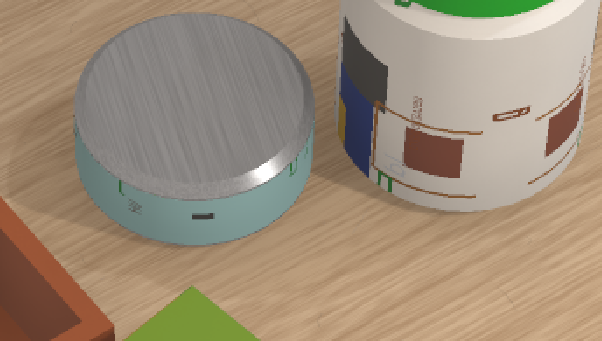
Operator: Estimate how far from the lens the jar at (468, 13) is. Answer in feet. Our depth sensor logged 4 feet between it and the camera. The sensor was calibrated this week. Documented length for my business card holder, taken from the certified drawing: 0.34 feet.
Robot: It's 4 feet away.
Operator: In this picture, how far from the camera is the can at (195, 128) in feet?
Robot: That's 4 feet.
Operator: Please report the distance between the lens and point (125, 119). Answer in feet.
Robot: The depth is 4 feet.
